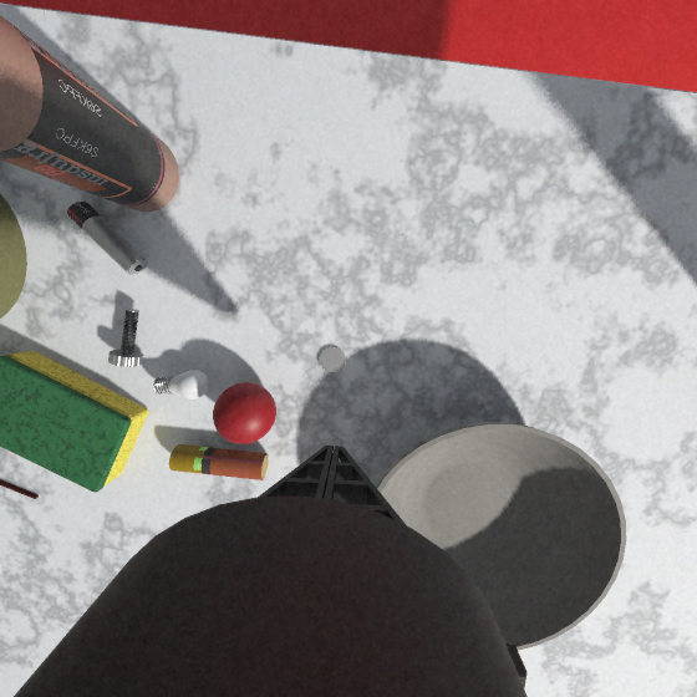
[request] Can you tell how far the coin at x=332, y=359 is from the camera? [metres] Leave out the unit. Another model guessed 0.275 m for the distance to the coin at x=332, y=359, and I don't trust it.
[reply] 0.217
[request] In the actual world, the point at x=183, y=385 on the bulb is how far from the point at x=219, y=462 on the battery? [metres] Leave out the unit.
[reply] 0.059
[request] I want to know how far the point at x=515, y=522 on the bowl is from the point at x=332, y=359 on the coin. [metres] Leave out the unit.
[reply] 0.181
